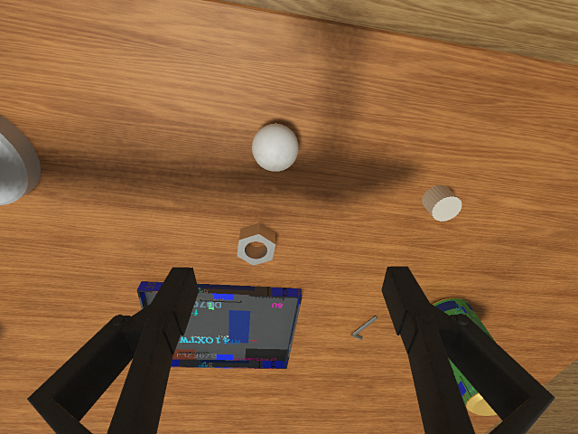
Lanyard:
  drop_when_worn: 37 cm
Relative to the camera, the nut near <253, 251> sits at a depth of 32.2 cm.
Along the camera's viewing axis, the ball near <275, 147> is 22.6 cm out.
